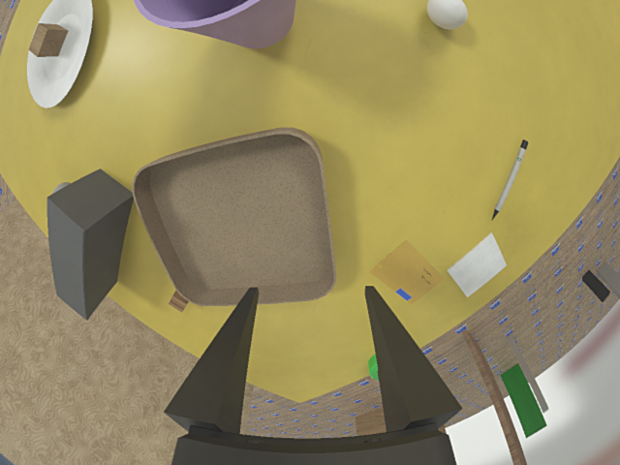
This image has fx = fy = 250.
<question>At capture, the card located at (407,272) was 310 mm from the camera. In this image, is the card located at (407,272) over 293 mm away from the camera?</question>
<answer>Yes.</answer>
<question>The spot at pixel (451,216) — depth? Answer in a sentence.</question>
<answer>Along the camera's viewing axis, the spot at pixel (451,216) is 269 mm out.</answer>
